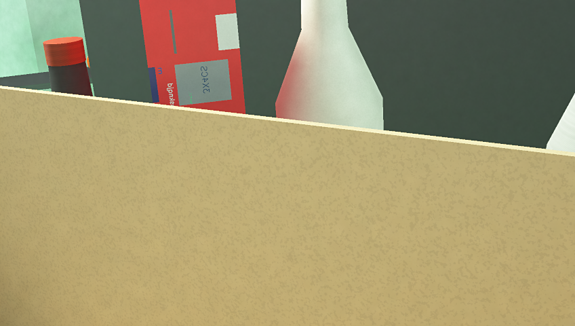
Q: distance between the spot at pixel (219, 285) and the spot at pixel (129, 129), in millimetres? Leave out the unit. 103
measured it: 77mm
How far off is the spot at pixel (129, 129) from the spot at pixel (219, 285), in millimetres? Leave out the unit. 77
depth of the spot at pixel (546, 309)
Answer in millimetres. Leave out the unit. 235
